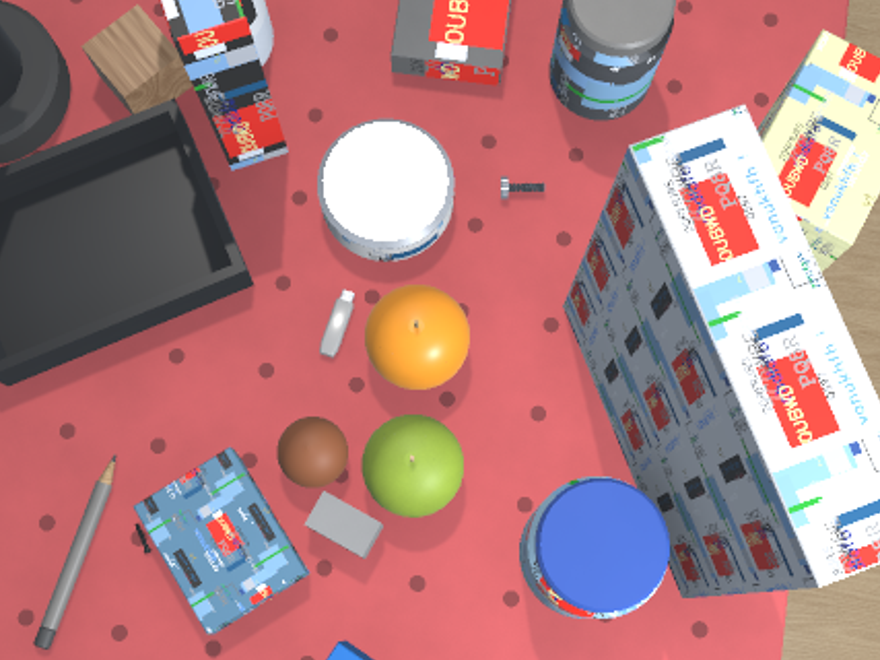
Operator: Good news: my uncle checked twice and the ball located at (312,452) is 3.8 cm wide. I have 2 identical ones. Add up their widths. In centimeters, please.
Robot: 7.6 cm
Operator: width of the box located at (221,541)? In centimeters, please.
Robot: 6.2 cm
